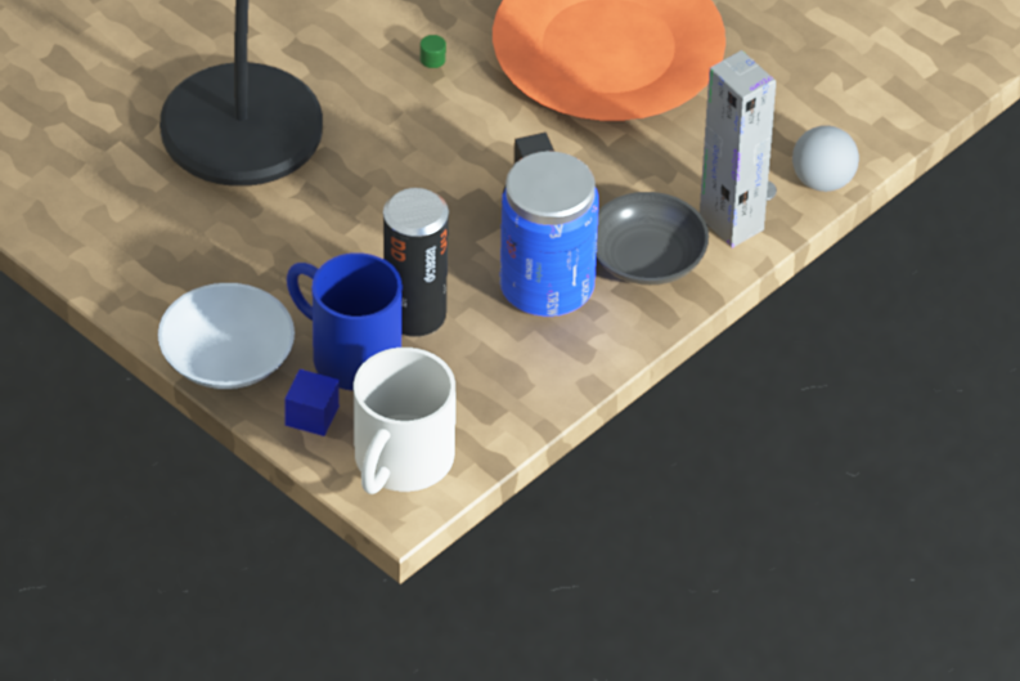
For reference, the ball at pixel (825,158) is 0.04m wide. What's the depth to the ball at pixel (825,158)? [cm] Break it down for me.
Physical size ≈ 4.0 cm (given)
Opposite edges: (792, 158), (857, 158)
Size in the image = 857 − 792 = 65 px
Focal length ≈ 5160 px
Depth = focal length × physical size / size in the image = 5160 × 4.0 / 65 = 317.5 cm
